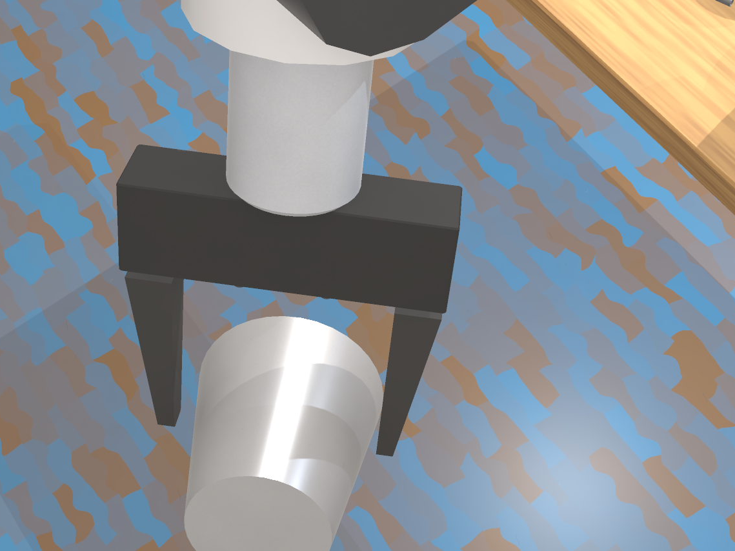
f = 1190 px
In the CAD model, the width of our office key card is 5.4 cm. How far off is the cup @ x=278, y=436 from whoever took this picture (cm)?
Approx. 49.1 cm
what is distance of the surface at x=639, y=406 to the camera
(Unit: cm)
Approx. 162.1 cm
